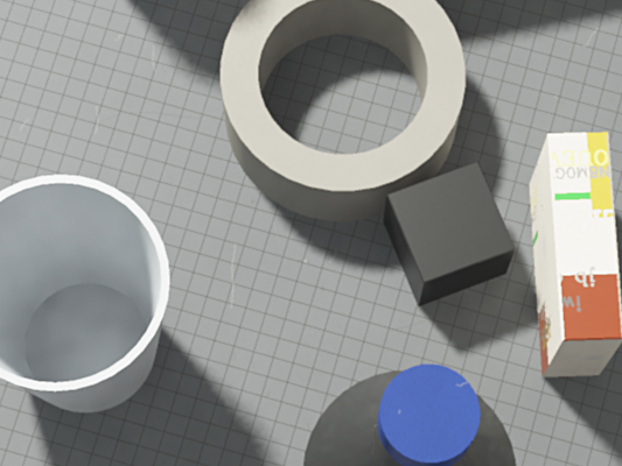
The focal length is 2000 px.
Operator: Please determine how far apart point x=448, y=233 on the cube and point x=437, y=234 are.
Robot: 0.5 centimetres
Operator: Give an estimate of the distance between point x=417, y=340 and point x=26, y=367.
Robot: 17.7 centimetres
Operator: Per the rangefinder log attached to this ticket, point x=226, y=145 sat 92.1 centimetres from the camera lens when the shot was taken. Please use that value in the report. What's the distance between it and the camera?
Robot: 92.1 centimetres
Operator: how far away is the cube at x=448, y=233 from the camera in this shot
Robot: 86.5 centimetres
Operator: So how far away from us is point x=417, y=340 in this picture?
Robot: 89.6 centimetres
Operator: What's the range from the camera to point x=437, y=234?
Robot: 86.5 centimetres
